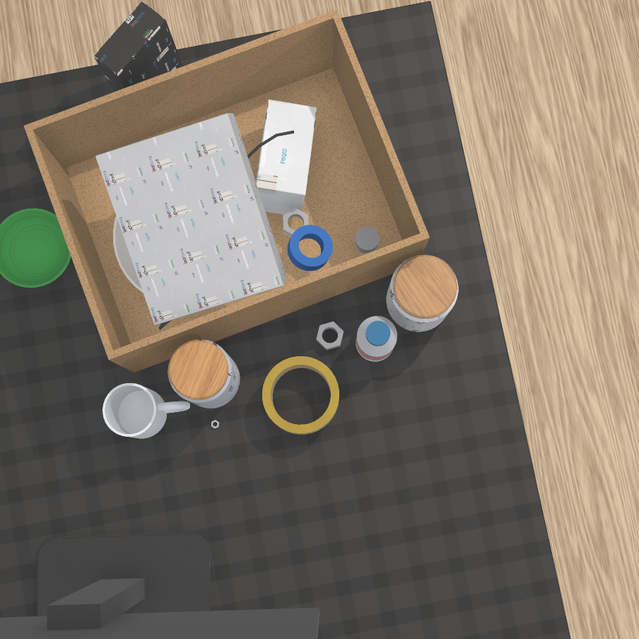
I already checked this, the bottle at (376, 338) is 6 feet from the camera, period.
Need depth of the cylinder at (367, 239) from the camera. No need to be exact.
6 feet from the camera.
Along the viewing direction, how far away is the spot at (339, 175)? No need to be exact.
Depth: 7 feet.
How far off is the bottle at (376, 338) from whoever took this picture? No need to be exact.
Based on your figure, 6 feet.
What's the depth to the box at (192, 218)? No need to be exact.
The camera is 6 feet from the box at (192, 218).
